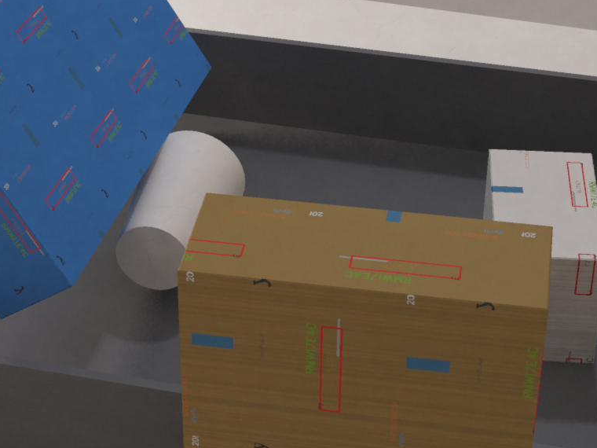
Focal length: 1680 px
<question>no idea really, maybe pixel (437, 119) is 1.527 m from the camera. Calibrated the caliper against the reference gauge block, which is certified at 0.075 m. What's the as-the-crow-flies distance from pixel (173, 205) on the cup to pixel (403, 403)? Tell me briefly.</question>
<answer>Straight-line distance, pixel (173, 205) on the cup to pixel (403, 403): 0.343 m.</answer>
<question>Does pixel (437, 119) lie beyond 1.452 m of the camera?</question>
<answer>No.</answer>
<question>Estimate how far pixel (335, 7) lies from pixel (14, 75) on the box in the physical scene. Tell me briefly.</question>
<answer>Straight-line distance, pixel (14, 75) on the box to pixel (335, 7): 0.492 m.</answer>
